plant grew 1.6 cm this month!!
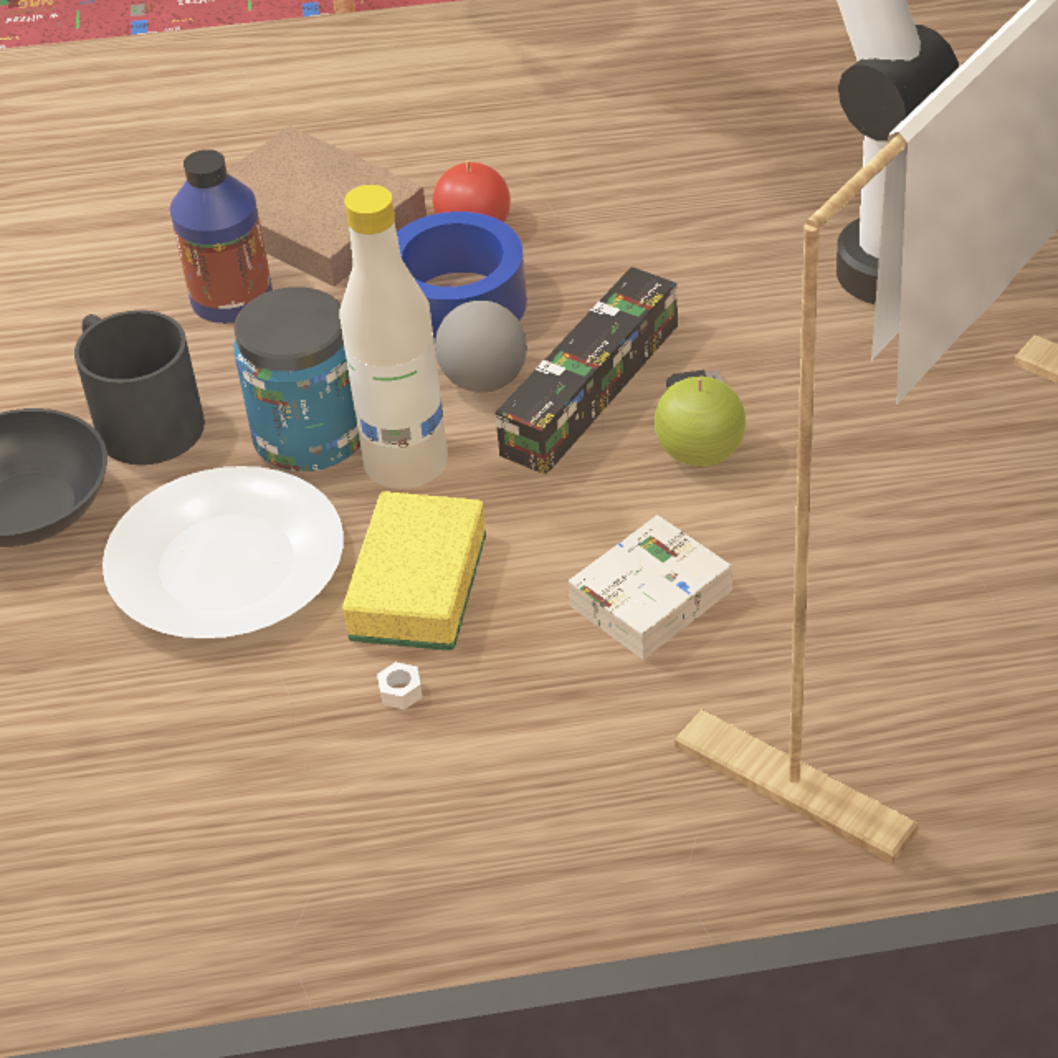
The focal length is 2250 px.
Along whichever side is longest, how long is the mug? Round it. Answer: 11 cm
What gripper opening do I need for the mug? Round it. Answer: 7 cm
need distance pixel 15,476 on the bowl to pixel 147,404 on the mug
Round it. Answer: 11 cm
